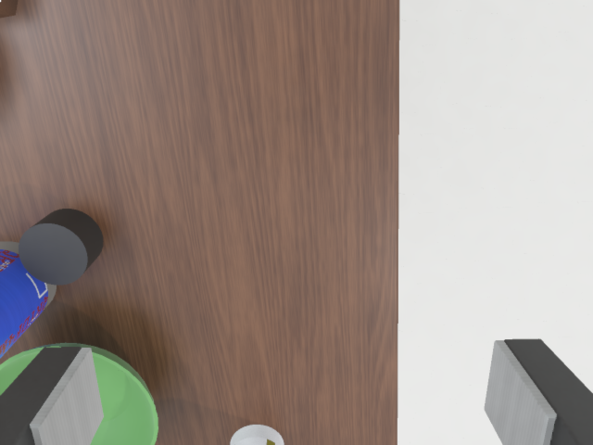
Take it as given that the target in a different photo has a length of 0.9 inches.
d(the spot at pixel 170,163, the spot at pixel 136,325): 5.7 inches
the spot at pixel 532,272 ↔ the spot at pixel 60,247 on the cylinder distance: 52.3 inches
